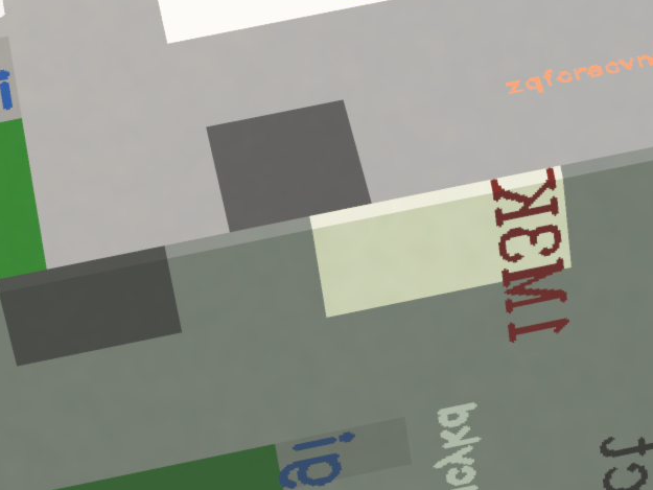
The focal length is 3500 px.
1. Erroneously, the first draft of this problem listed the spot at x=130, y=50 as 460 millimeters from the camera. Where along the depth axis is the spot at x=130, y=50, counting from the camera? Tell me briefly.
Close to 317 millimeters.
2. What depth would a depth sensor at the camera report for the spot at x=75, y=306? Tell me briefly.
Around 299 millimeters.
